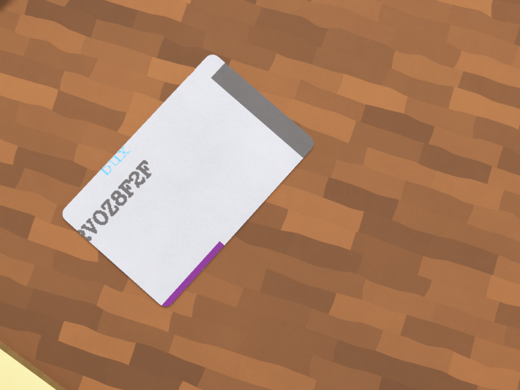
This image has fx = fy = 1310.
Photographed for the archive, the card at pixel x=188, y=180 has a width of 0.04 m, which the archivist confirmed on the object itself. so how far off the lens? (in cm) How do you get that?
Real size = 4.0 cm (as stated)
Edge pixels: (136, 132), (241, 226)
Size in the image = √((241 - 136)² + (226 - 132)²) = 141 px
Depth = focal length · real size / size in the image = 1310 · 4.0 / 141 = 37.2 cm
